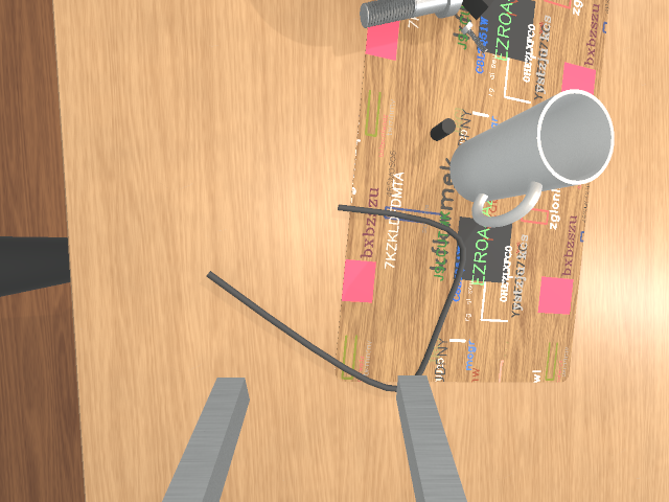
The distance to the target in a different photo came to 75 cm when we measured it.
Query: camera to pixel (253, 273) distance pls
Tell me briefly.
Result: The depth of pixel (253, 273) is 29.8 cm.
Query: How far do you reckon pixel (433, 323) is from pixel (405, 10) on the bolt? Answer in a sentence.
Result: A straight line from pixel (405, 10) on the bolt to pixel (433, 323) would be 31.9 cm long.
